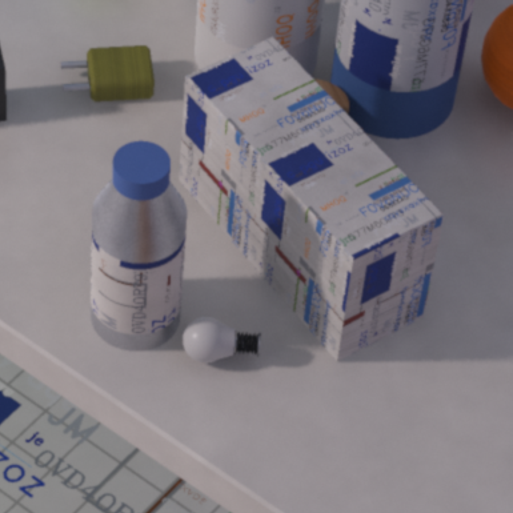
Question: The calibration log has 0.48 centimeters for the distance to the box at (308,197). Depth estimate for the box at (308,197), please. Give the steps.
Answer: 0.48 centimeters can't be right, so I'll go by the picture.
Real span ≈ 18.3 cm
Endpoints: (200, 71), (416, 318)
Apparent span = √((416 − 200)² + (318 − 71)²) = 328 px
Focal length ≈ 2240 px
Depth = focal length × real span / apparent span = 2240 × 18.3 / 328 = 125.0 cm
